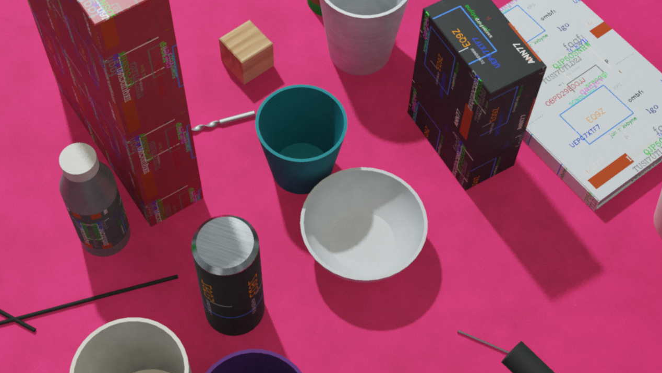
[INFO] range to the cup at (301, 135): 100.9 centimetres.
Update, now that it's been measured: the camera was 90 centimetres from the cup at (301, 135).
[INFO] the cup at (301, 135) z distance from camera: 90 centimetres.
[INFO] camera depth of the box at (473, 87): 78.7 centimetres.
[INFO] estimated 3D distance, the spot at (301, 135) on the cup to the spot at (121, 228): 17.4 centimetres.
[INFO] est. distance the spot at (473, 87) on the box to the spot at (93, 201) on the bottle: 29.7 centimetres.
